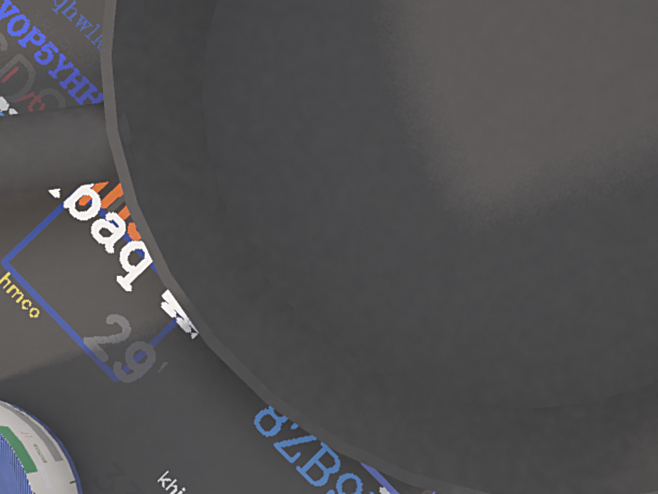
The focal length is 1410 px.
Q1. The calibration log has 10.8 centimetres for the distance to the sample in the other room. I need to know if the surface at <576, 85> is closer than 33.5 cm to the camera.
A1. No.

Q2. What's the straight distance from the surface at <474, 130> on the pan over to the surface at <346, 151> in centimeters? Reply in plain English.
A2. 3.8 cm

